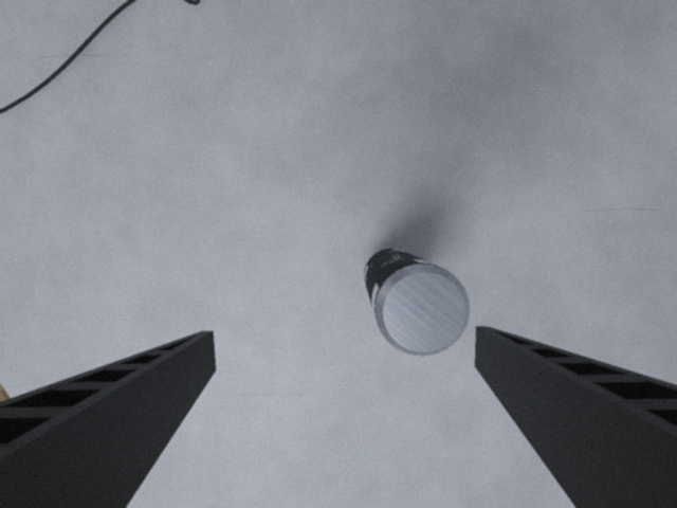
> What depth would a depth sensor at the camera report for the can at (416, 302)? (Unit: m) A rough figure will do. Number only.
0.17
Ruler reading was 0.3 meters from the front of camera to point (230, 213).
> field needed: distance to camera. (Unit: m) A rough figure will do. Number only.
0.3
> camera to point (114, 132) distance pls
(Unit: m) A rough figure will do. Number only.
0.3
